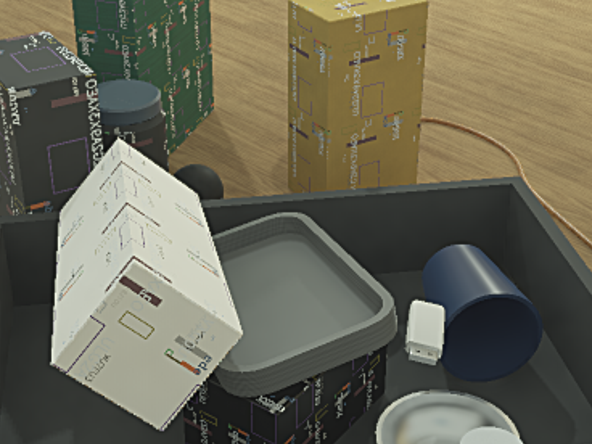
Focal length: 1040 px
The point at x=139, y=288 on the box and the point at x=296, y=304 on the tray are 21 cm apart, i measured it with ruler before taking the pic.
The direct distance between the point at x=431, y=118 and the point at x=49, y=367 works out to 63 cm.
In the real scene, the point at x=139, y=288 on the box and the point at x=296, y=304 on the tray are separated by 21 cm, point to point.
